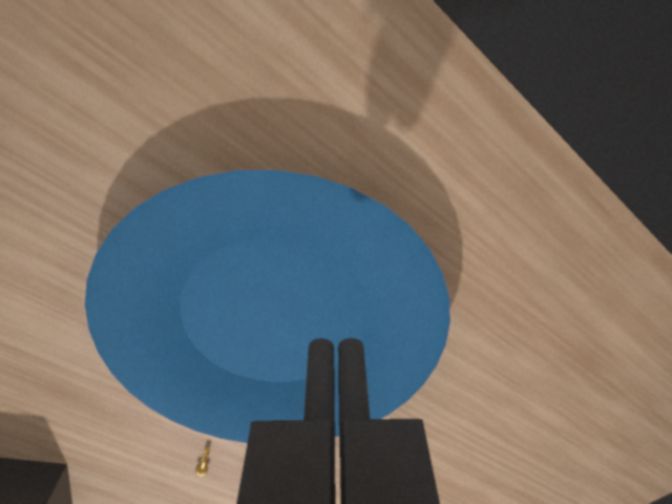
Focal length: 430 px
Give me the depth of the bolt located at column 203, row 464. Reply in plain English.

Measured from the camera, the bolt located at column 203, row 464 is 9 inches away.

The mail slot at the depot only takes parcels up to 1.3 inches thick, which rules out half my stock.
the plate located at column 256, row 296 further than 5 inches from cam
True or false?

true

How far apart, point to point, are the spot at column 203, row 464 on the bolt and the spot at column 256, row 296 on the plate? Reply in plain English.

The 3D distance between the spot at column 203, row 464 on the bolt and the spot at column 256, row 296 on the plate comes to 5 inches.

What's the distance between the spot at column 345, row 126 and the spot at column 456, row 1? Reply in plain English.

A straight line from the spot at column 345, row 126 to the spot at column 456, row 1 would be 2 inches long.

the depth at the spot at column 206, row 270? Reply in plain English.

The depth of the spot at column 206, row 270 is 7 inches.

